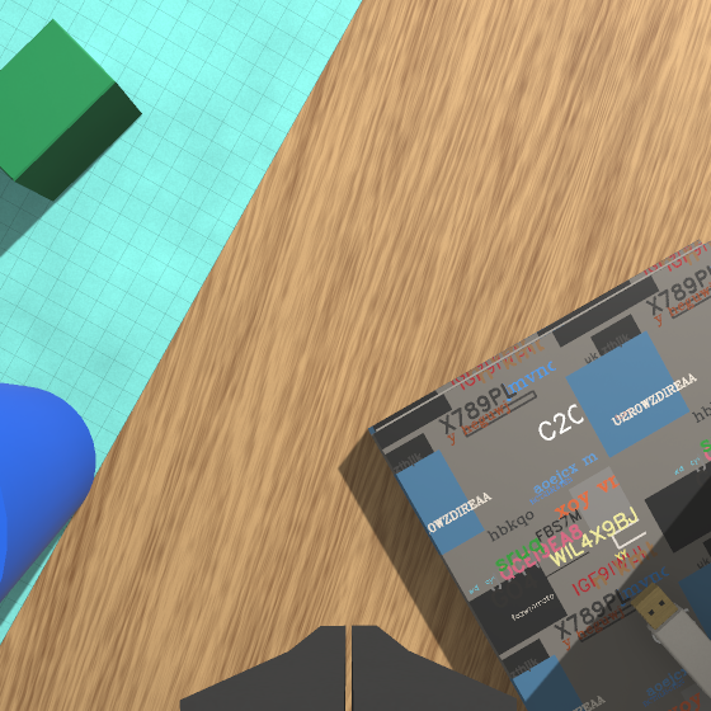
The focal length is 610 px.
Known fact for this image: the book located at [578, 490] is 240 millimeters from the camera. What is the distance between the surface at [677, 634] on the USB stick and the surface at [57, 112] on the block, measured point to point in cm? 29.9 cm.
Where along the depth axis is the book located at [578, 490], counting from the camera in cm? 24 cm.
